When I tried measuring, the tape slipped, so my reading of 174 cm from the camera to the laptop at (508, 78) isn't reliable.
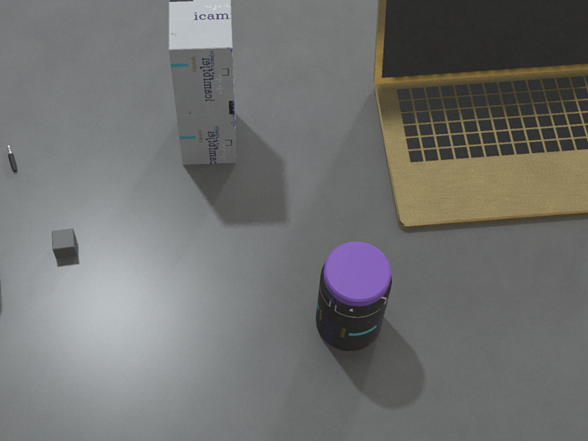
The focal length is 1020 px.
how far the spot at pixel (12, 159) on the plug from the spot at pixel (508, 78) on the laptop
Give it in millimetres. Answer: About 640 millimetres apart.
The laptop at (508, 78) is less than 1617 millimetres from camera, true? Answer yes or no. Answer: yes
